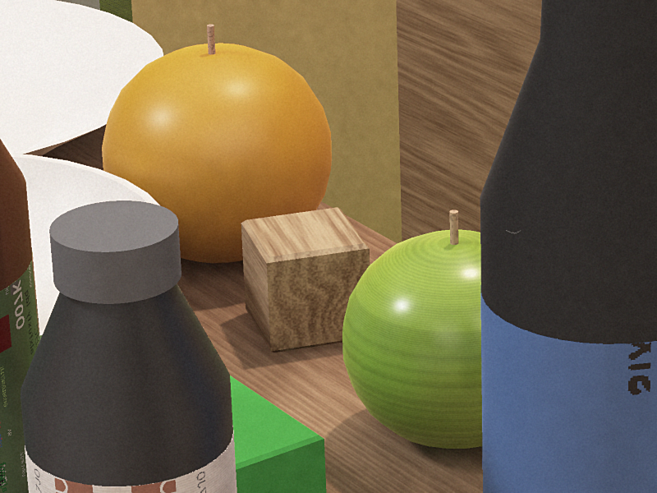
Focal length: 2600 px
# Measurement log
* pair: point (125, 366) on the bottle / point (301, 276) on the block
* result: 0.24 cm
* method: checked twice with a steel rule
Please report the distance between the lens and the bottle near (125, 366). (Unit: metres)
Approx. 0.6 m
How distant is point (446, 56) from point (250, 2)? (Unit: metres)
Approx. 0.7 m
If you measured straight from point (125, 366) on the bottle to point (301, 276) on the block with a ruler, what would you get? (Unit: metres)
That 0.24 cm doesn't fit this picture. I'd estimate 0.24 m.
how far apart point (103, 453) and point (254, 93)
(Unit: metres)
Approx. 0.3 m
